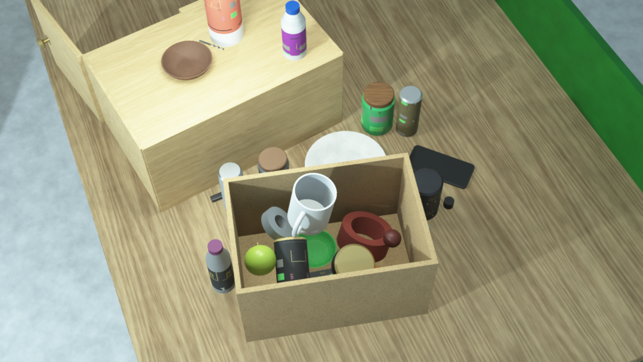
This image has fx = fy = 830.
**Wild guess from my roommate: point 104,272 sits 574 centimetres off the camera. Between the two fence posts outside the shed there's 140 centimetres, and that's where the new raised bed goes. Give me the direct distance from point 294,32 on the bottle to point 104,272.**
131 centimetres

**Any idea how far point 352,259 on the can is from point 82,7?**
112 centimetres

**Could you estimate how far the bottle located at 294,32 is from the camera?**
174 centimetres

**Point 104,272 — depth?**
270 centimetres

